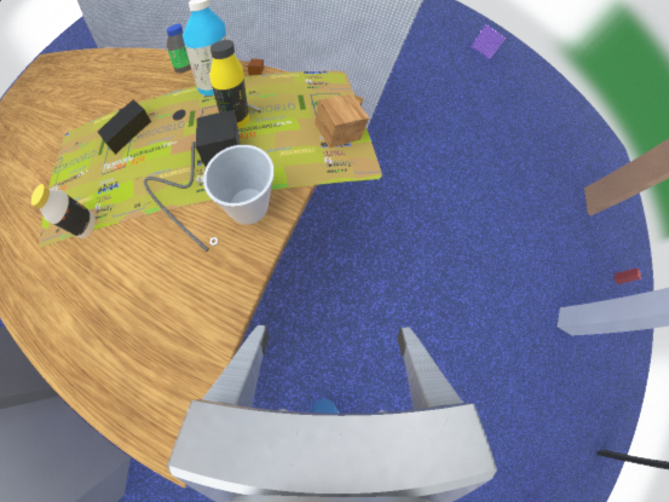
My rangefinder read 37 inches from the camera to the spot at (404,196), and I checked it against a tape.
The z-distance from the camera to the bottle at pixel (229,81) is 8.9 inches.
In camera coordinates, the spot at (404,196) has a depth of 37 inches.
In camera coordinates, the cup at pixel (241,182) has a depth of 10.5 inches.
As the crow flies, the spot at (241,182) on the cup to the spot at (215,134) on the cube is 2.4 inches.
